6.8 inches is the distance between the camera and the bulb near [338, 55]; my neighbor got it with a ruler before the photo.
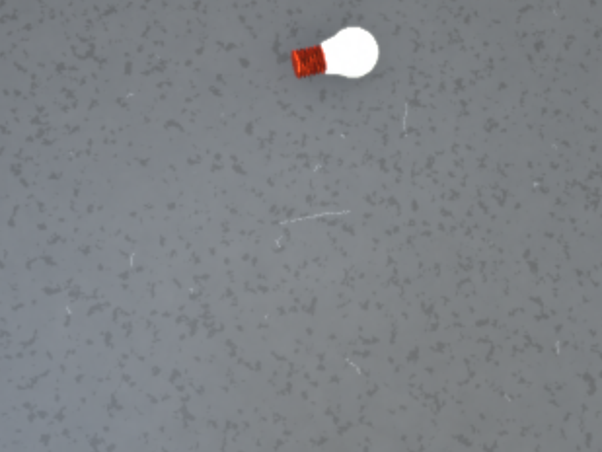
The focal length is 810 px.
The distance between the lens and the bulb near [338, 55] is 6.8 inches.
